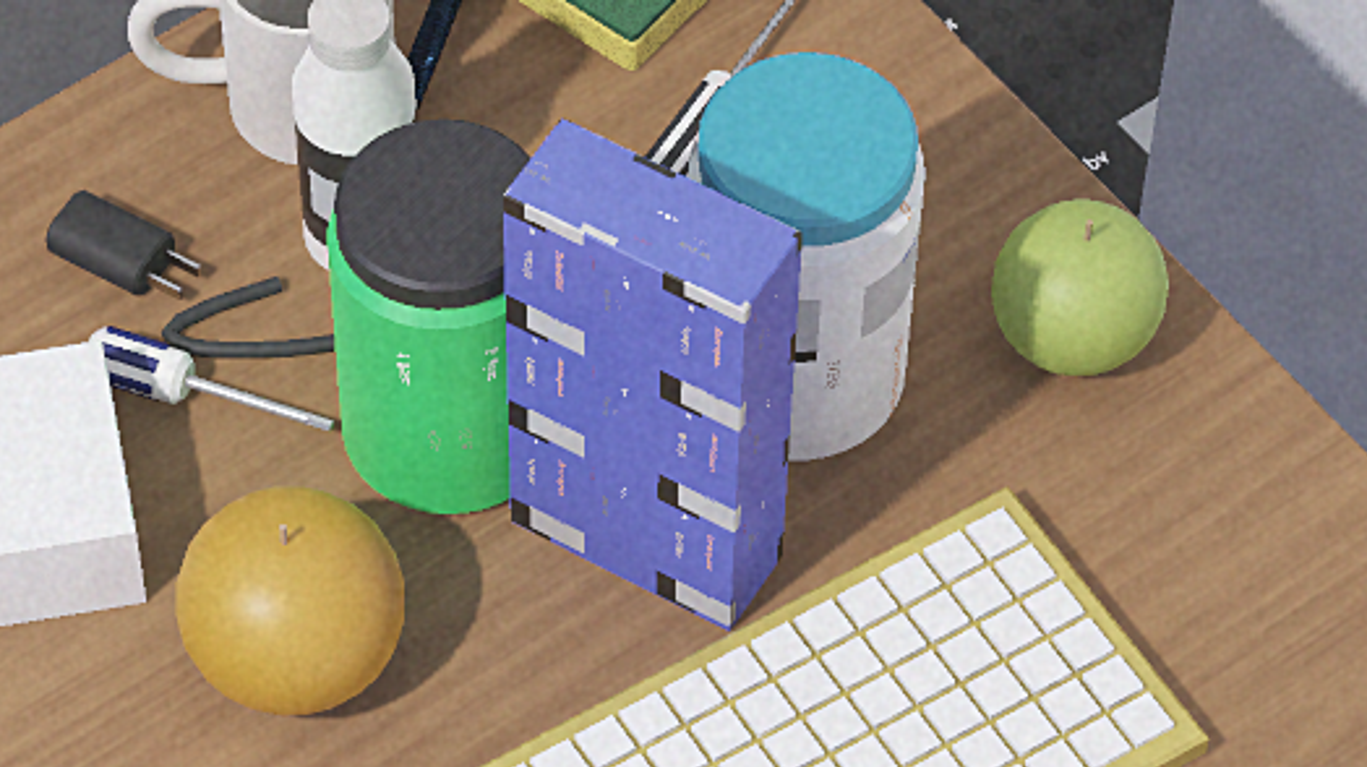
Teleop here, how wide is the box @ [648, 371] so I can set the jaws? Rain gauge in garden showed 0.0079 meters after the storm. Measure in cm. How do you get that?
Depth ≈ 171.6 cm
Edges: (506, 365), (790, 383)
Span in the image = √((790 − 506)² + (383 − 365)²) = 285 px
Focal length ≈ 4860 px
Real span = depth × span in the image / focal length = 171.6 × 285 / 4860 = 10.1 cm
